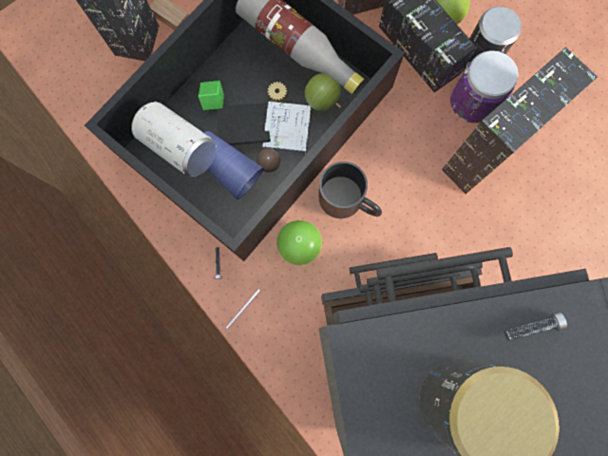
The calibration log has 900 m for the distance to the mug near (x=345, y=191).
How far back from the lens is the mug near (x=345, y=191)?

It looks closer to 905 millimetres, so I'd double-check that 900 m.

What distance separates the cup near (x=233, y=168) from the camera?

830 millimetres

